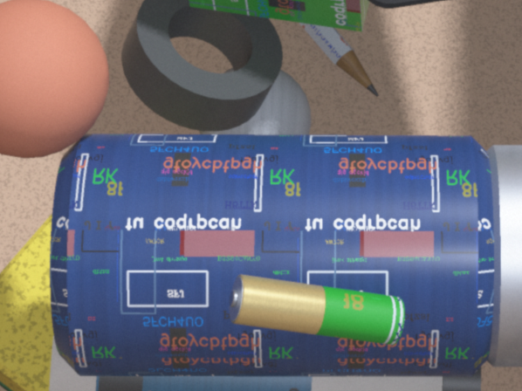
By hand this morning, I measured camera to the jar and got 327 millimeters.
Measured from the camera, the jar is 327 millimeters away.
